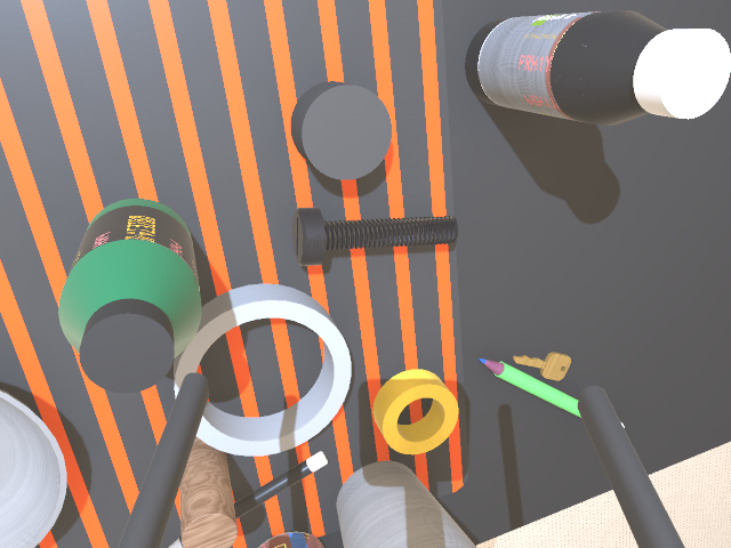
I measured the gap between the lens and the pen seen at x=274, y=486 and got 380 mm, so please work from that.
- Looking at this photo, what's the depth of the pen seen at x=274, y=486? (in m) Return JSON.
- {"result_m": 0.38}
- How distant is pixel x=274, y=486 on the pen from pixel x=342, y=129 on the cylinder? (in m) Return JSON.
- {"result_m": 0.227}
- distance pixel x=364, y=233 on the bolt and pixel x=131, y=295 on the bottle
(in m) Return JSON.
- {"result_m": 0.14}
